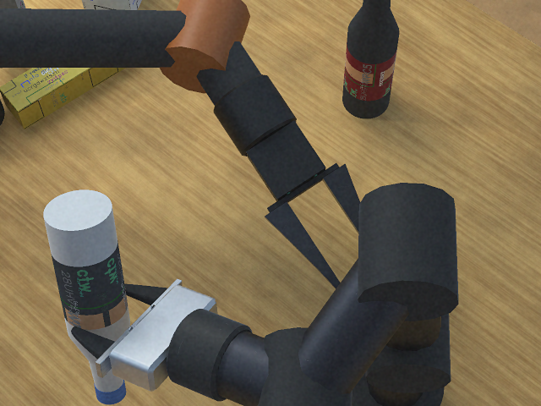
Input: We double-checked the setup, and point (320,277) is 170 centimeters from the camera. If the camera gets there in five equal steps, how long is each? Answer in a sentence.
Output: Going by the figure you gave, it's 34 centimeters.
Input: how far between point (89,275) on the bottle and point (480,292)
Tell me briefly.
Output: 68.7 centimeters
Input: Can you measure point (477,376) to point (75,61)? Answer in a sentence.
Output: I get 76.8 centimeters.
